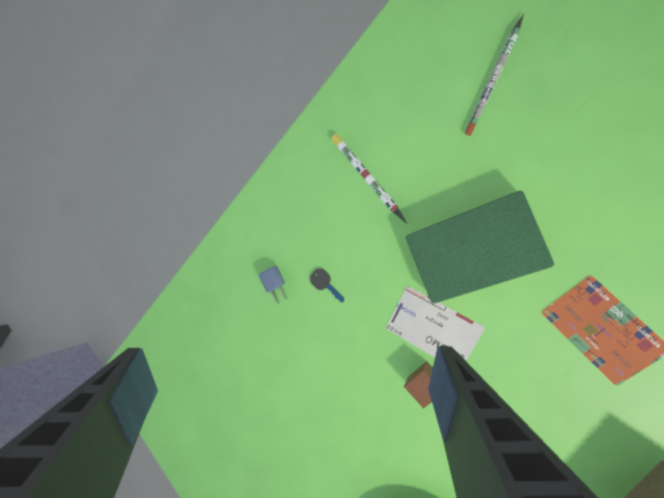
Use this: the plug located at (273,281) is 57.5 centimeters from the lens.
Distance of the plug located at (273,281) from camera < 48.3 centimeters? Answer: no
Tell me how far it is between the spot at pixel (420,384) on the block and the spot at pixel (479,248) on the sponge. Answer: 19.6 centimeters
